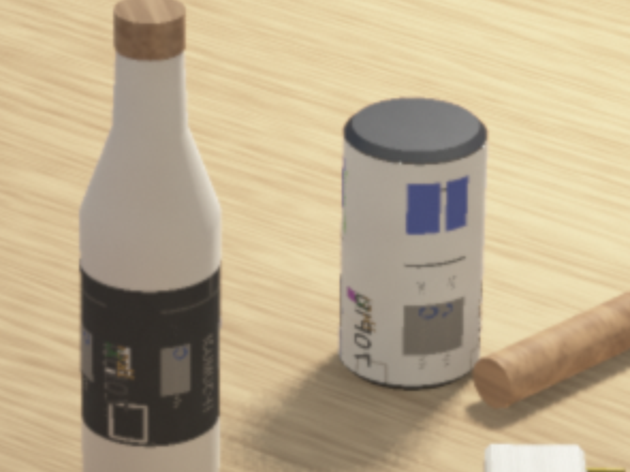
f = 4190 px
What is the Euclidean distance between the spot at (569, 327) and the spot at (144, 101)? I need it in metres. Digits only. 0.29
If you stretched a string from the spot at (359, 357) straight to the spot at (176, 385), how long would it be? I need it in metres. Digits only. 0.16
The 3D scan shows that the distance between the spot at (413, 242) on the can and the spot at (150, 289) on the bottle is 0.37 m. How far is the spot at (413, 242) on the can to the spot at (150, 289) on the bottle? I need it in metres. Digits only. 0.37
